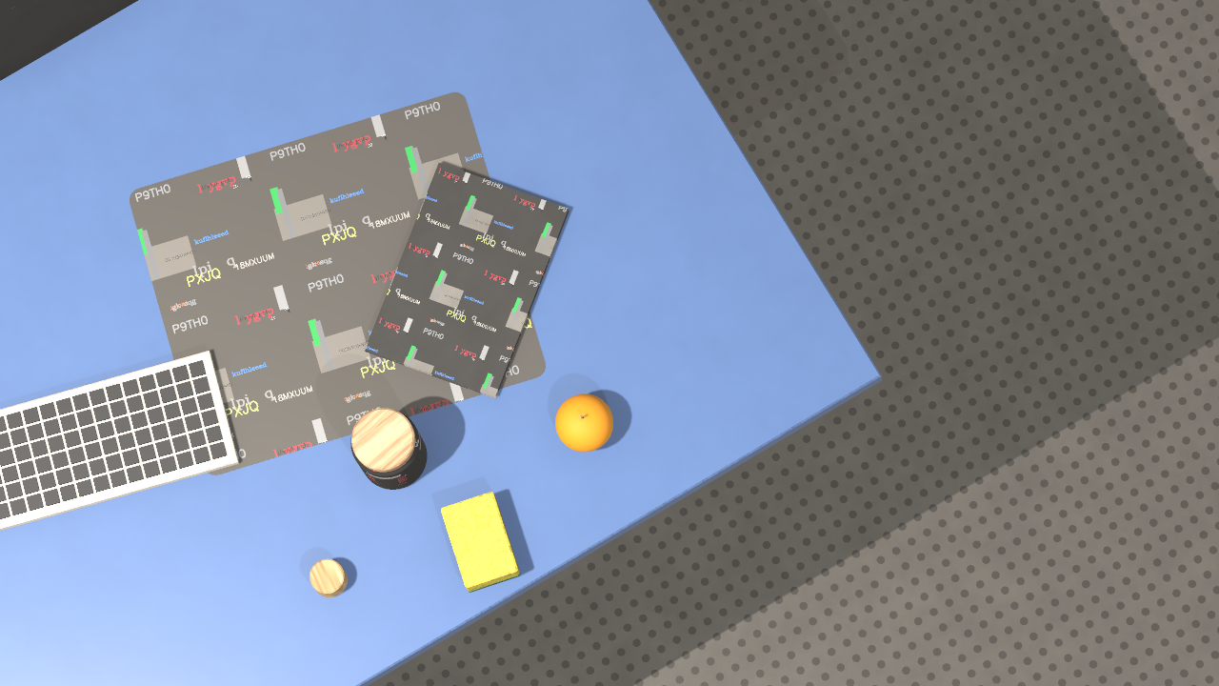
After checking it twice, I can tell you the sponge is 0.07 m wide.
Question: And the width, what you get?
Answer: 0.07 m

